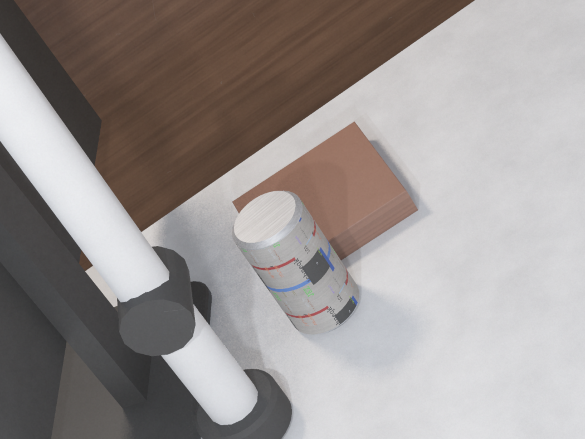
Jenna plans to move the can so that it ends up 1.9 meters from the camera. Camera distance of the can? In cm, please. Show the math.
Physical size ~ 6.5 cm
Edges: (264, 284), (328, 241)
Apparent size = sqrt((328 - 264)**2 + (284 - 241)**2) = 77 px
Focal length ~ 1750 px
Depth = focal length * physical size / apparent size = 1750 * 6.5 / 77 = 147.7 cm
